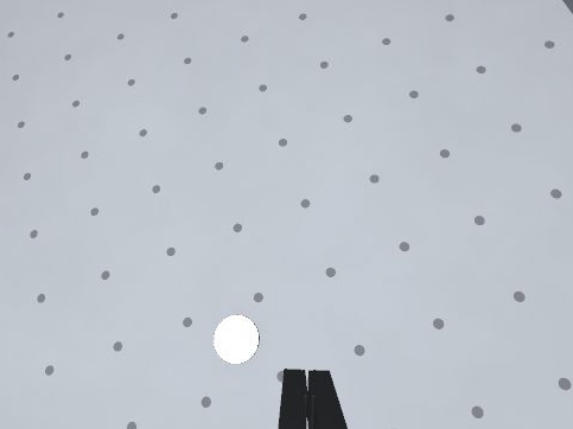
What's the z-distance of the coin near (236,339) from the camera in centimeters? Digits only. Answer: 19.9
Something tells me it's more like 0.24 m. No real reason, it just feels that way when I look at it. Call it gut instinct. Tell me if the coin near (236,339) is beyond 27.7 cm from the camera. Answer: no
